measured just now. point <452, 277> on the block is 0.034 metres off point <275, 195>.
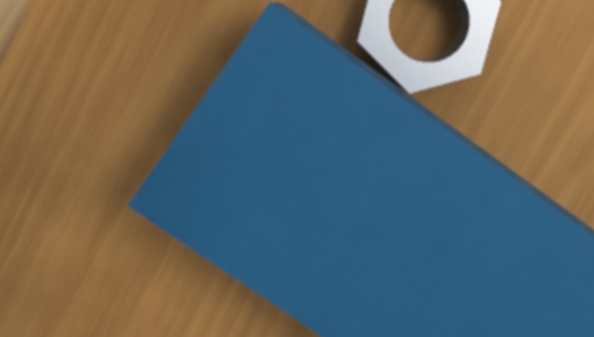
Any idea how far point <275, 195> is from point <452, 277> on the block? 0.034 metres
